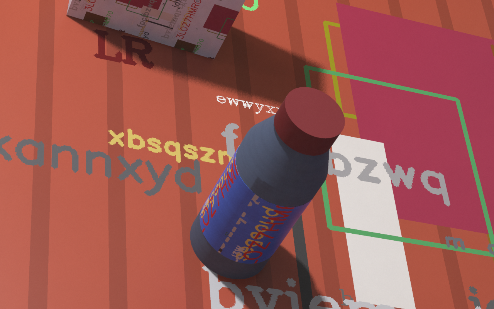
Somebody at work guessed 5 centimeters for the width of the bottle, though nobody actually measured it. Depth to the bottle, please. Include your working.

True span ≈ 4.3 cm
Edges: (232, 157), (306, 207)
Apparent span = √((306 - 232)² + (207 - 157)²) = 89 px
Focal length ≈ 1200 px
Distance from the camera = focal length · true span / apparent span = 1200 · 4.3 / 89 = 58.0 cm
